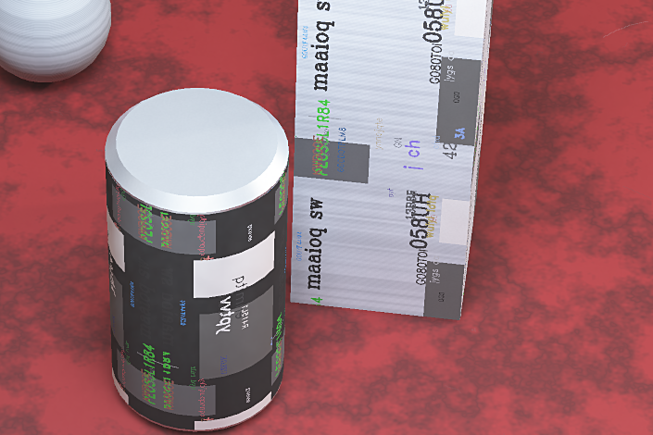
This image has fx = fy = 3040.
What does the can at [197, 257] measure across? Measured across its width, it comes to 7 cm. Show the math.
Real size = 7.0 cm, as given
No estimate is needed, so the answer is 7.0 cm.
